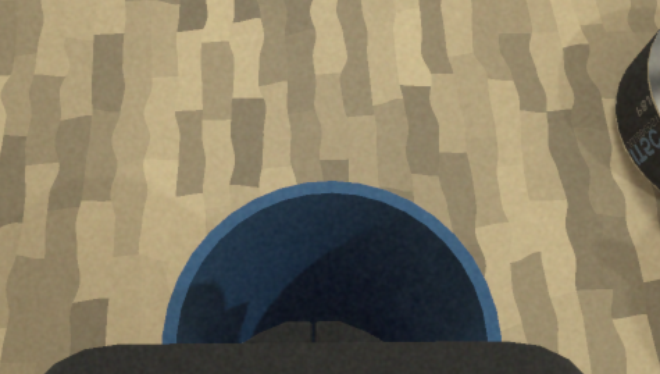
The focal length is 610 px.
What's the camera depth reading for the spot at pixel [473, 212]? 239 mm
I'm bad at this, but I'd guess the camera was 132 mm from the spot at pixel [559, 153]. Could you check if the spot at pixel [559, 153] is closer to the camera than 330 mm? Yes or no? Yes
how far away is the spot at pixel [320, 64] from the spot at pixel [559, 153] 105 mm
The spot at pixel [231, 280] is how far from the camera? 153 mm
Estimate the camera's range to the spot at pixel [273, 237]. 152 mm
